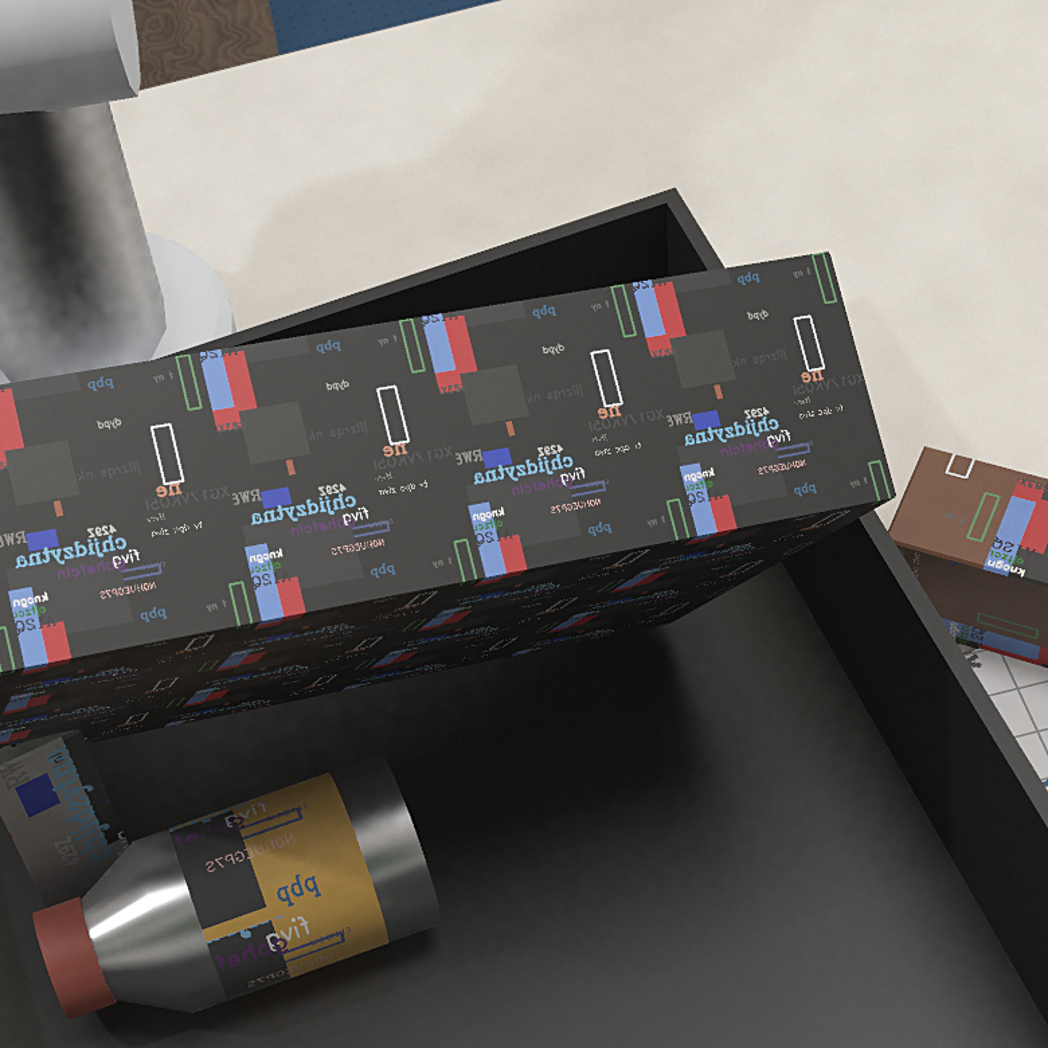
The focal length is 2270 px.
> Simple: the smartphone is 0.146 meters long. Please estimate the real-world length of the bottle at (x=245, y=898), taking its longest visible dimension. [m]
0.102 meters
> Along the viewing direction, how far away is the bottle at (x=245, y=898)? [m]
0.584 meters
